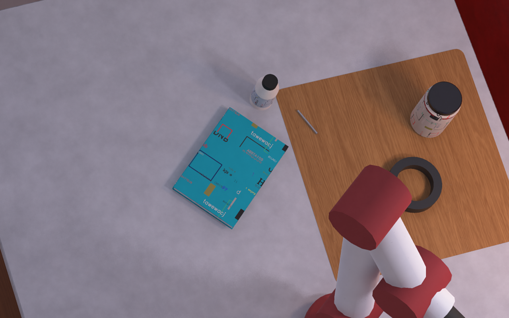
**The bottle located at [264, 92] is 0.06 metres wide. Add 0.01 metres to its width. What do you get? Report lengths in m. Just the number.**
0.07

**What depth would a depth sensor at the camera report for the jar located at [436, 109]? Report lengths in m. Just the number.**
5.18

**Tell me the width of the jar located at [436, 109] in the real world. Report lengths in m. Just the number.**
0.1

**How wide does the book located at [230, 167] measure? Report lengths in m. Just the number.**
0.19

